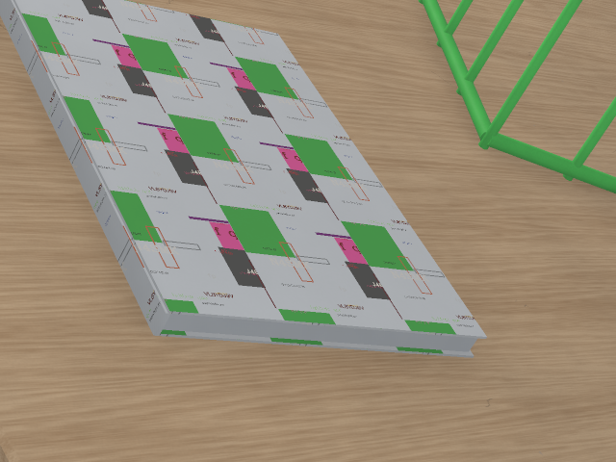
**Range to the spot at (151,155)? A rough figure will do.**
around 54 cm

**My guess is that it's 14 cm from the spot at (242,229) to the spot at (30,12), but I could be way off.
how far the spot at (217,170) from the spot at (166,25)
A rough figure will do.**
around 10 cm

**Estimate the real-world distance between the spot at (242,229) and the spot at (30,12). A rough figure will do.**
around 13 cm

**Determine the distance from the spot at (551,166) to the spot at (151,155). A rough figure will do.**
around 25 cm

